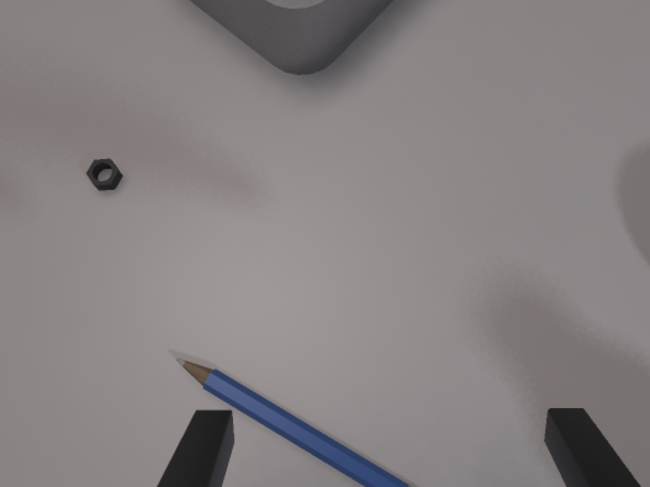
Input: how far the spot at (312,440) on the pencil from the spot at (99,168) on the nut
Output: 0.159 meters.
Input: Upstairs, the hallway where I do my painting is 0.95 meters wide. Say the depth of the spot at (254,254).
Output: 0.288 meters.
